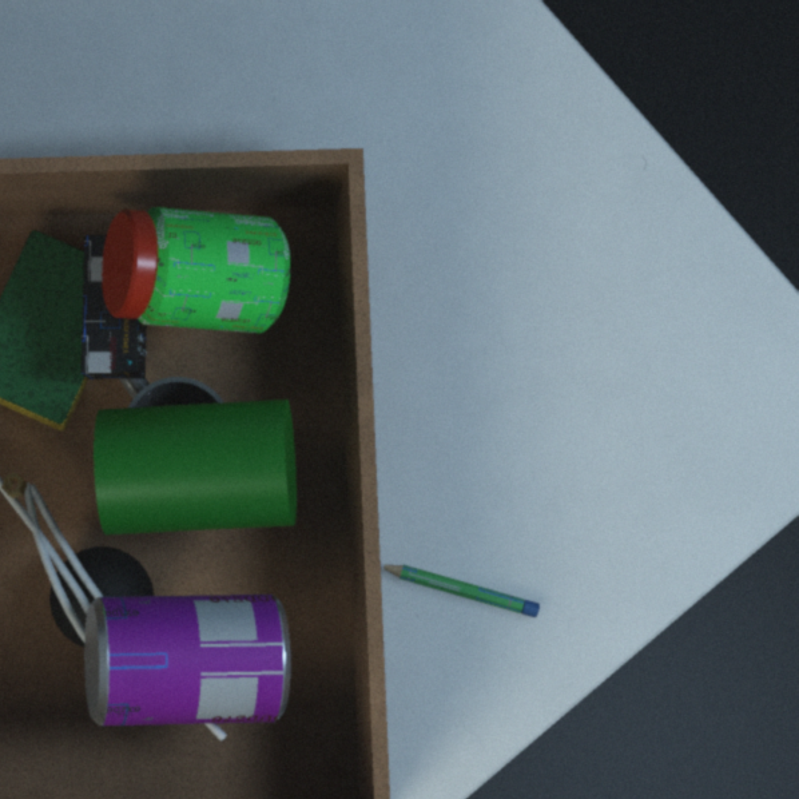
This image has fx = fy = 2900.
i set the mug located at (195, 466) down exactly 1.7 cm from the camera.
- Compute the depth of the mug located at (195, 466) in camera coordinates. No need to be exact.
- That 1.7 cm doesn't fit this picture. I'd estimate 1.7 metres.
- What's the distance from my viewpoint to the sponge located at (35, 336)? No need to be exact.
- 1.8 metres or so.
